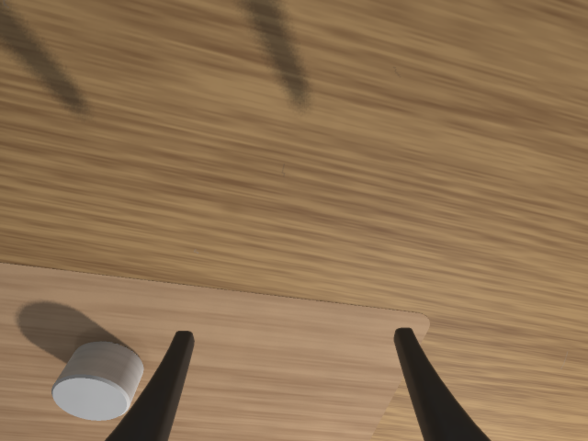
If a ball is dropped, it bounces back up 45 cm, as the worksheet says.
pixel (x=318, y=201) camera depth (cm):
14.4
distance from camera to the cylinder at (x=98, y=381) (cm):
16.5
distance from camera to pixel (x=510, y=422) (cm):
23.1
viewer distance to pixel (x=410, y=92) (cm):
12.3
